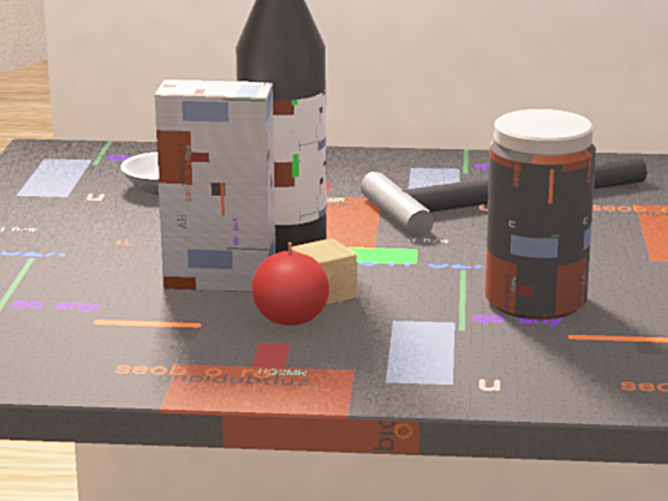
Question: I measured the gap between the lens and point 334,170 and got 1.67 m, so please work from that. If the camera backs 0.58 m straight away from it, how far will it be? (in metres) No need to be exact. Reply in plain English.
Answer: That comes to 2.25 m.

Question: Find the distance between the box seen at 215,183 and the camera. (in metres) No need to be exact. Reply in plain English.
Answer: The camera is 1.35 m from the box seen at 215,183.

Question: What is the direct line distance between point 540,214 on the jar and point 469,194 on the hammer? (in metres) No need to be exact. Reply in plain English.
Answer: I get 0.27 m.

